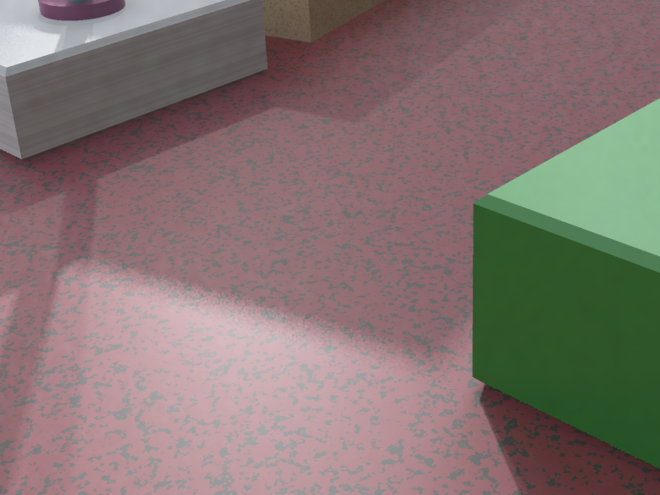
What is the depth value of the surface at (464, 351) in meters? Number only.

0.264

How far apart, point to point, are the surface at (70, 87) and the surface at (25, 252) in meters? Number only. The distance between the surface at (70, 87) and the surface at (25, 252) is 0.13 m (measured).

0.13

